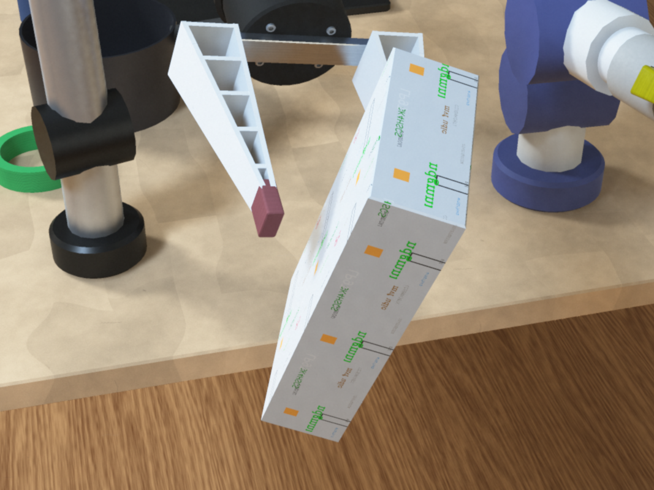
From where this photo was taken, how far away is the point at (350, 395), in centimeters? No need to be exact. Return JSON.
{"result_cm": 55}
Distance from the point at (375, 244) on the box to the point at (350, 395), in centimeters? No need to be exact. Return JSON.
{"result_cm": 11}
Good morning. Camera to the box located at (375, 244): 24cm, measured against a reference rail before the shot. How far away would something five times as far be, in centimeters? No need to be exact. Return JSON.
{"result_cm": 120}
